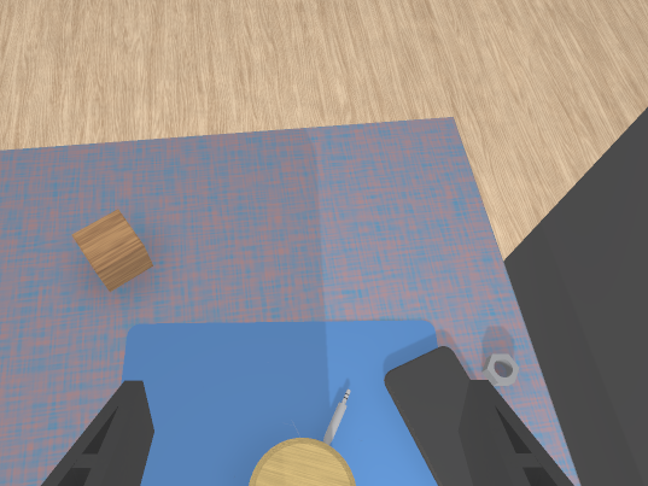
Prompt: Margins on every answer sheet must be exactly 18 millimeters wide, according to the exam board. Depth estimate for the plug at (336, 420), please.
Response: 440 millimeters

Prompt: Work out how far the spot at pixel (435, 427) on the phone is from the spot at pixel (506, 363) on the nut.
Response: 92 millimeters

